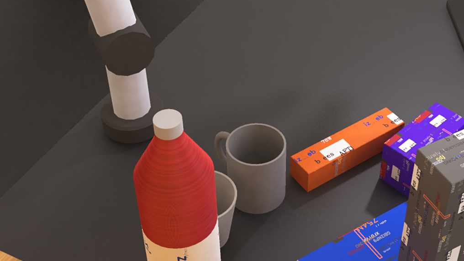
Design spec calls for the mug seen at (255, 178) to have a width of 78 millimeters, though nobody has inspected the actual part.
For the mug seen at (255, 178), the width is 86 millimeters.
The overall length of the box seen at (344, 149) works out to 197 millimeters.
